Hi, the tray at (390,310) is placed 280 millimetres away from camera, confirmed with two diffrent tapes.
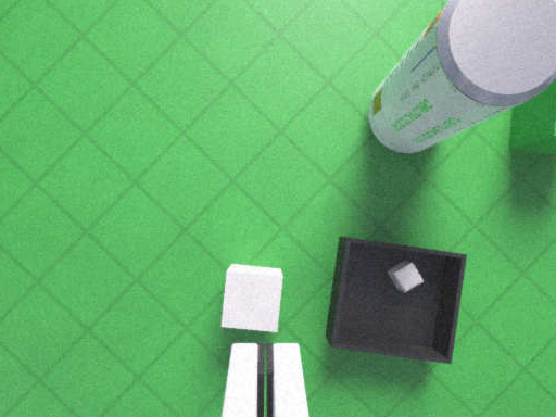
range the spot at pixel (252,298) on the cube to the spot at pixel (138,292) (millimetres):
104
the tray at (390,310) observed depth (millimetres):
280
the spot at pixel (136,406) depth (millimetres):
272
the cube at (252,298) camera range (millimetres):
240
